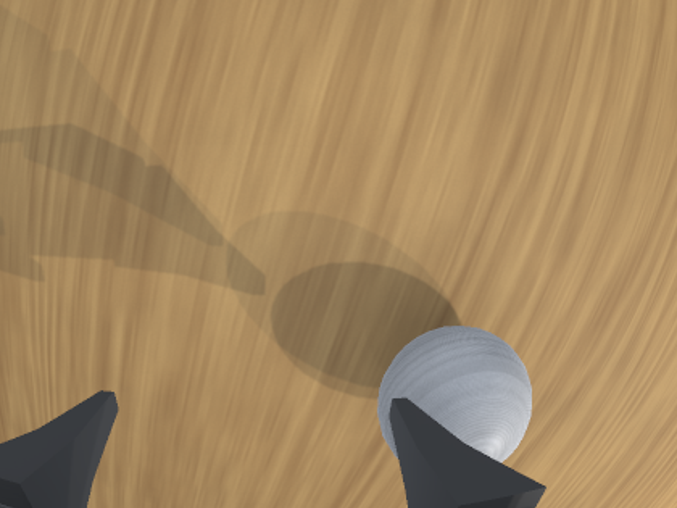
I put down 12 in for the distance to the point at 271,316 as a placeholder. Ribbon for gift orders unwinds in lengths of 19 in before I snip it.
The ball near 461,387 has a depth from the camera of 4.7 in.
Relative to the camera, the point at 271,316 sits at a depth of 6.2 in.
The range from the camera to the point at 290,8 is 4.8 in.
